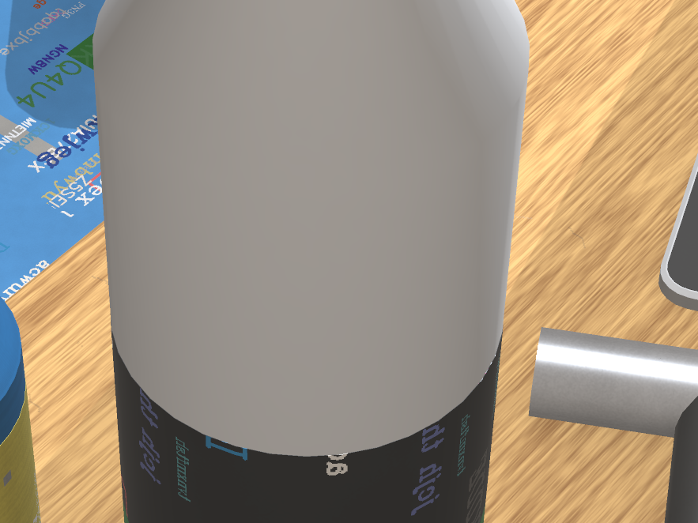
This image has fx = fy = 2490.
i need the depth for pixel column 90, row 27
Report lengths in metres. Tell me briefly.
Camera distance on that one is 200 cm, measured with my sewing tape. The camera depth at pixel column 90, row 27 is 2 metres.
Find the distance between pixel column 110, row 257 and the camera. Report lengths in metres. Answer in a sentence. Along the camera's viewing axis, pixel column 110, row 257 is 0.539 metres out.
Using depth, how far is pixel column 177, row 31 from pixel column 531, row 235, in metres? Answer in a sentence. A straight line from pixel column 177, row 31 to pixel column 531, row 235 would be 0.342 metres long.
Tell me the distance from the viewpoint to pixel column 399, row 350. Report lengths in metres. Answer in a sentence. Pixel column 399, row 350 has a depth from the camera of 0.52 metres.
